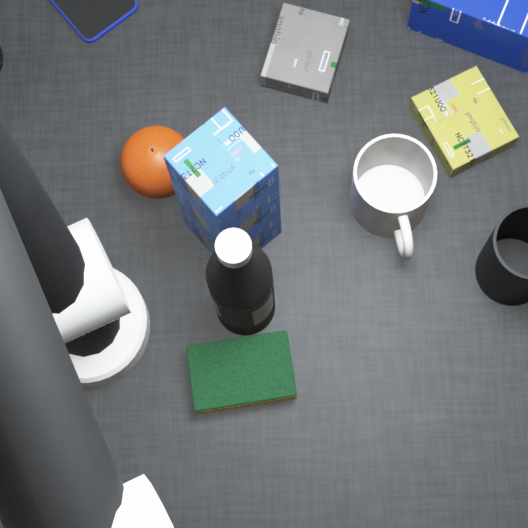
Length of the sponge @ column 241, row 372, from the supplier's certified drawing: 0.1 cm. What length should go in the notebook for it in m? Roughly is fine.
Roughly 0.1 meters. The 0.1 cm figure must have the wrong number or unit.
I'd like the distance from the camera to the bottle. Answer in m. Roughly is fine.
1 meter
